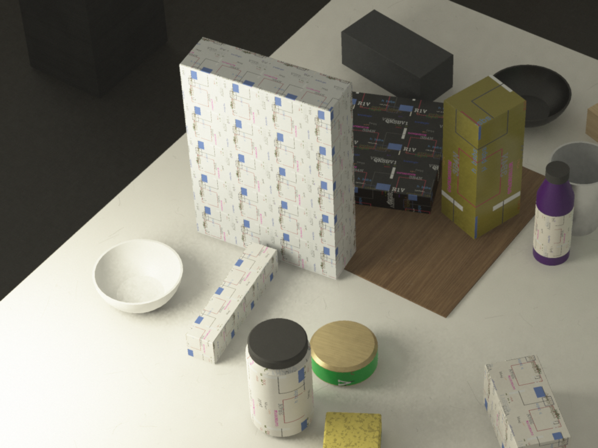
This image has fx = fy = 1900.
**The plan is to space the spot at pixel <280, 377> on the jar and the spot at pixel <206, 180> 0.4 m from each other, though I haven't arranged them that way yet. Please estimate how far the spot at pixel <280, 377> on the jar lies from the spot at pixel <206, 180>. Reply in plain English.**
My estimate is 0.36 m.

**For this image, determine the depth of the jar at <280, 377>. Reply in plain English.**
It's roughly 2.21 m from the lens.

